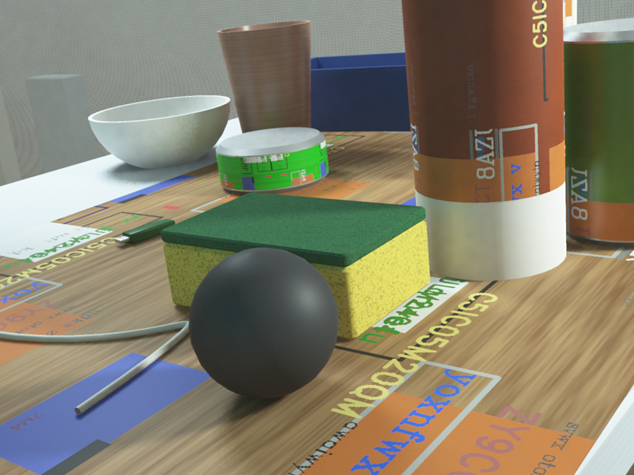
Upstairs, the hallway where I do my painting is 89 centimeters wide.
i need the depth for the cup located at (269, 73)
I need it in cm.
It's 68.6 cm away.

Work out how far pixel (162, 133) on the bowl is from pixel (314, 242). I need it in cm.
Estimated: 37.1 cm.

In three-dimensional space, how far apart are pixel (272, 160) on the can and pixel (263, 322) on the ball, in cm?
Estimated: 32.3 cm.

